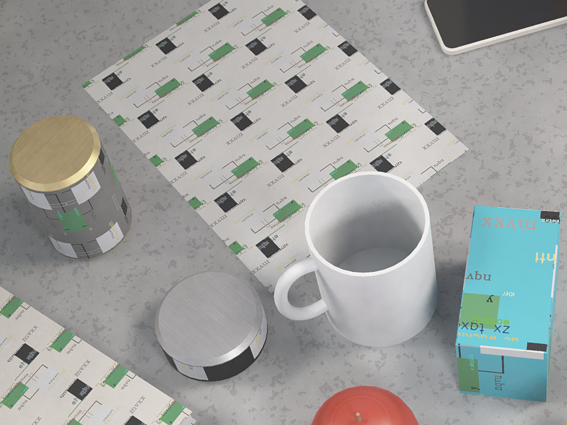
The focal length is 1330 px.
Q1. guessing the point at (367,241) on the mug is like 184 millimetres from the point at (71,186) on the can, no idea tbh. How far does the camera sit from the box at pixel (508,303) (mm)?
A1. 942 millimetres

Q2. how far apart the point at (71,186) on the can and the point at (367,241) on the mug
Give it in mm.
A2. 238 millimetres

